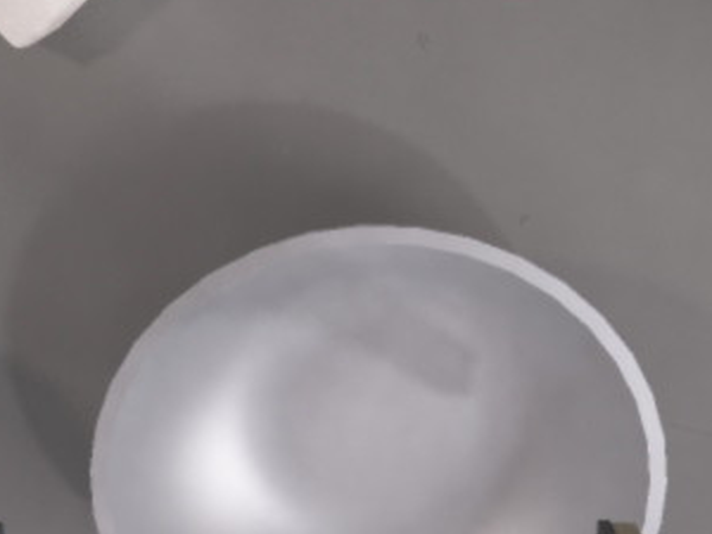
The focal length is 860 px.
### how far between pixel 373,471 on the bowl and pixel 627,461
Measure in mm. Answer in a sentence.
Measured in 3D, the distance from pixel 373,471 on the bowl to pixel 627,461 is 55 mm.

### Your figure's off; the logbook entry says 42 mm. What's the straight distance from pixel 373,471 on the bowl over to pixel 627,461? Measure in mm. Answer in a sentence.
The segment joining pixel 373,471 on the bowl and pixel 627,461 has a length of 42 mm.

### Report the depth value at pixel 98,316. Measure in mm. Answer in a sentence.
The range from the camera to pixel 98,316 is 142 mm.

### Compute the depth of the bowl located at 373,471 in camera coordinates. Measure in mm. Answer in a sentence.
The distance from the camera to the bowl located at 373,471 is 148 mm.

